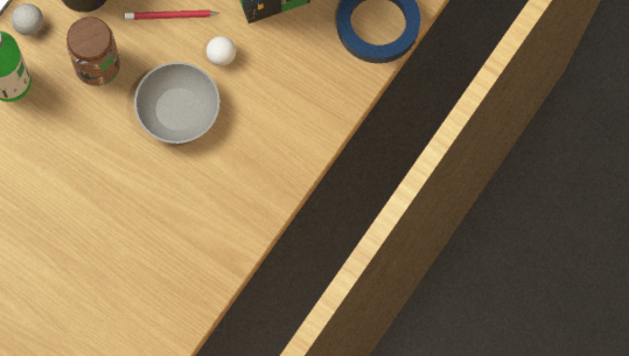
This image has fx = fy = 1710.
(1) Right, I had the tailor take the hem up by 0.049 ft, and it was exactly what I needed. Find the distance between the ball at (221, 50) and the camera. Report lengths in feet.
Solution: That's 7.4 ft.
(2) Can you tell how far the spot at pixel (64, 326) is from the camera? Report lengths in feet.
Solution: Somewhere near 7.2 ft.
